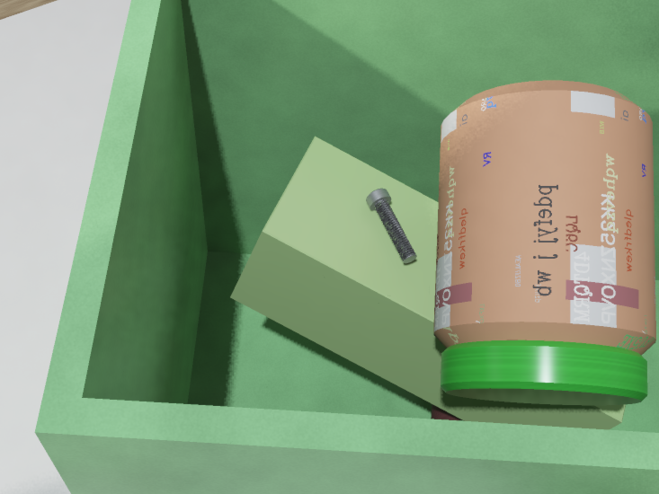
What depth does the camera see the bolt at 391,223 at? 35.7 cm
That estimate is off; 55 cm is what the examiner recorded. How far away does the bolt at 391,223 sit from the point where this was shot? 55 cm
